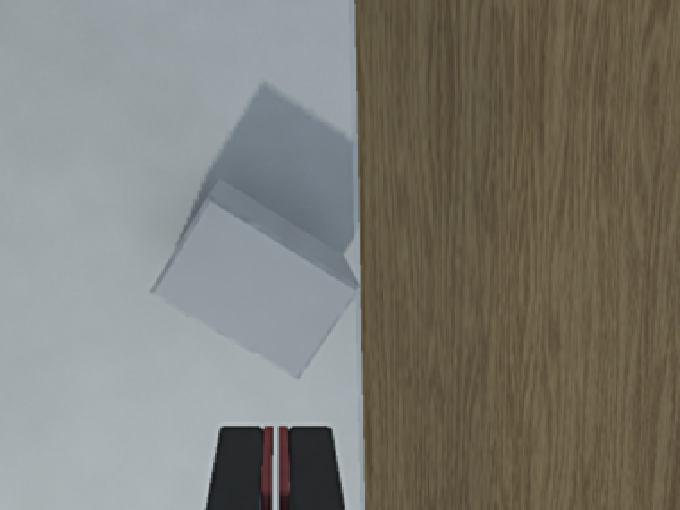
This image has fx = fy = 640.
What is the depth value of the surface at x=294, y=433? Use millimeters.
108 mm
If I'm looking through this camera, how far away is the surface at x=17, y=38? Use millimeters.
180 mm
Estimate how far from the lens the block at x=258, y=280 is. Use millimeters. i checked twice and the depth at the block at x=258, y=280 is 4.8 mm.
Roughly 163 mm. The 4.8 mm figure must have the wrong number or unit.
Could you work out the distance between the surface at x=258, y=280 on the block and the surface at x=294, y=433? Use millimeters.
62 mm
